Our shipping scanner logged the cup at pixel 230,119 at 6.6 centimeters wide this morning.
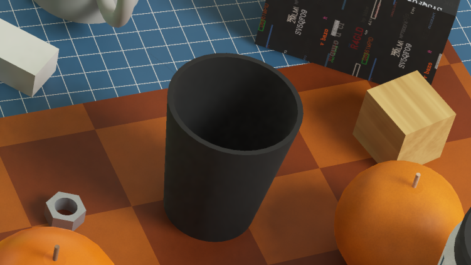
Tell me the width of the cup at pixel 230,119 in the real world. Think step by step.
Real size ≈ 6.6 cm (from the question)
Answer: 6.6 cm
